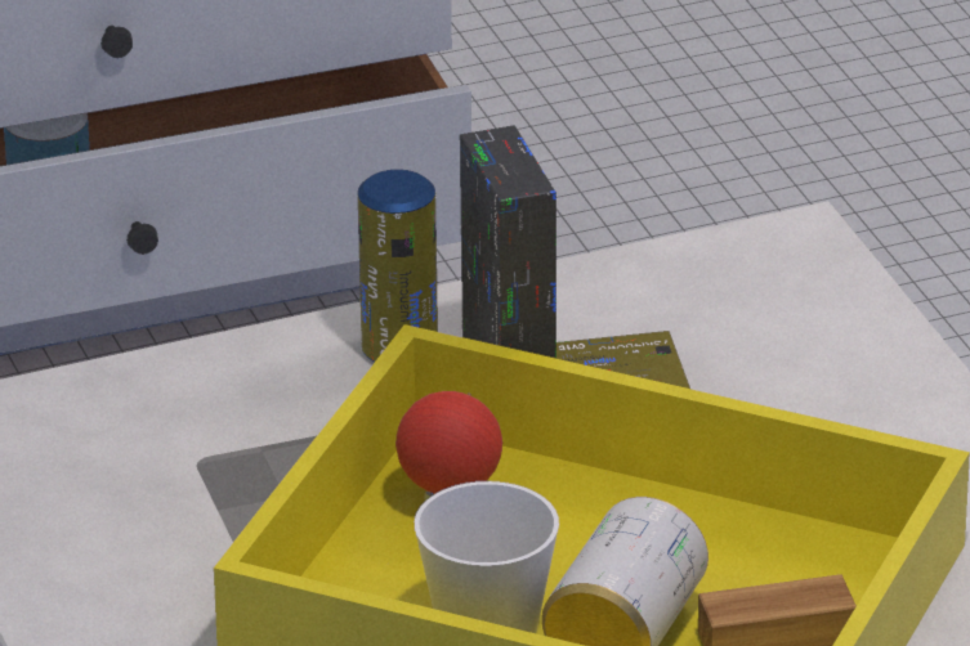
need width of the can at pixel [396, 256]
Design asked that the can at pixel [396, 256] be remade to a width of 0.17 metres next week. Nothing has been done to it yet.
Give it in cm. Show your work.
Depth ≈ 354.6 cm
Opposite edges: (360, 266), (436, 264)
Apparent span = sqrt((436 - 360)^2 + (266 - 264)^2) = 76 px
Focal length ≈ 5200 px
Actual span = depth * apparent span / focal length = 354.6 * 76 / 5200 = 5.2 cm
